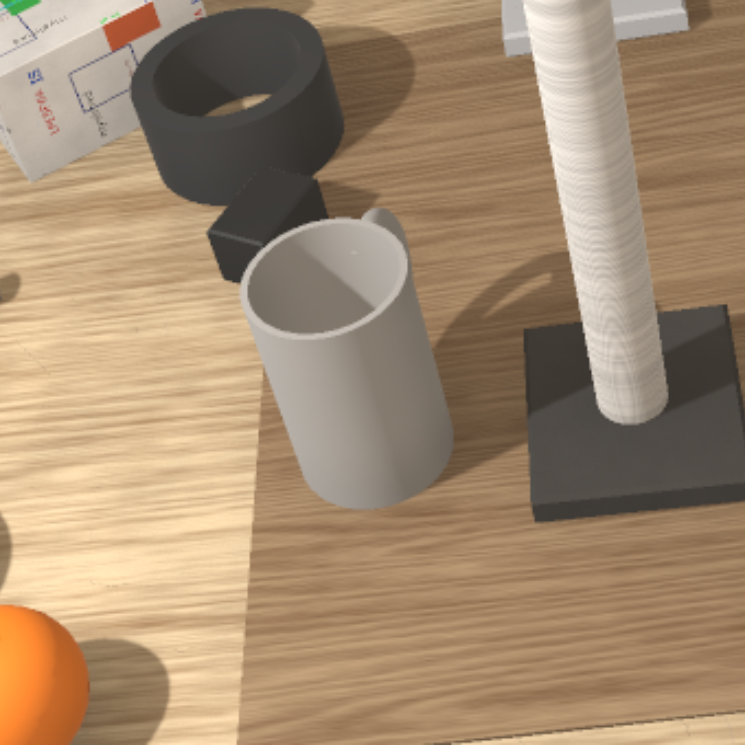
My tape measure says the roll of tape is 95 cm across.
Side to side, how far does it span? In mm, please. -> That 95 cm doesn't fit this picture. I'd estimate 95 mm.
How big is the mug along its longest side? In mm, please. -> 118 mm
